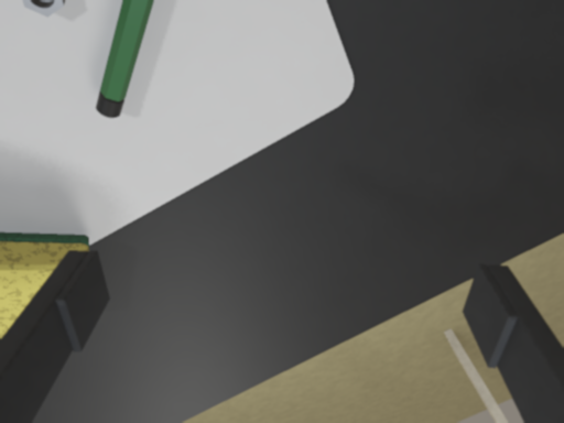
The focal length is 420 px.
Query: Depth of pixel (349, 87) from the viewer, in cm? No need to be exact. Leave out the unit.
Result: 21
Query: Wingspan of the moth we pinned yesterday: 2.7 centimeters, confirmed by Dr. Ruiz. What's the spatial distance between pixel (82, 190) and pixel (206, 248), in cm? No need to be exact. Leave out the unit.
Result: 8
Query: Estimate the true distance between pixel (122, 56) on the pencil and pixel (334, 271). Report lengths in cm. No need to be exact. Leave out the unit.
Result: 22
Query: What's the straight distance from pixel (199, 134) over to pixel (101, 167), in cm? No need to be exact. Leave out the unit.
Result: 5
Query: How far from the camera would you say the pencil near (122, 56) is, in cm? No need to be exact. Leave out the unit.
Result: 16
